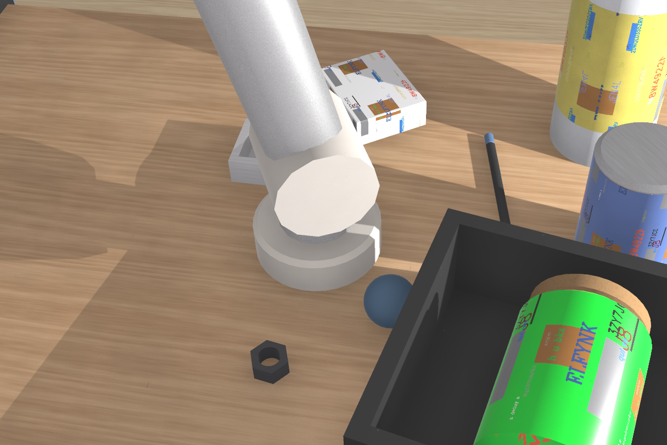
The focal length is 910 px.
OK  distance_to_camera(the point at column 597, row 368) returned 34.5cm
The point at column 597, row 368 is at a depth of 34.5cm.
